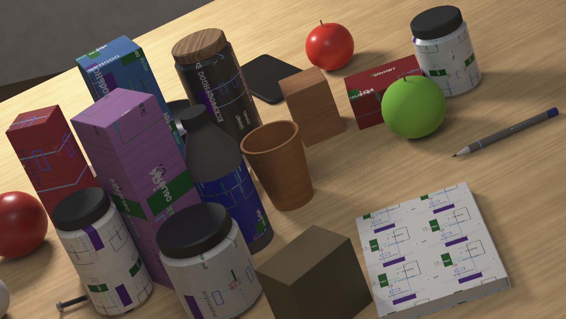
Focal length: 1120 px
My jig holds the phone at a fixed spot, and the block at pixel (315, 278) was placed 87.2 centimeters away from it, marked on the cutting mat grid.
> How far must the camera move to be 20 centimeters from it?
67.2 centimeters
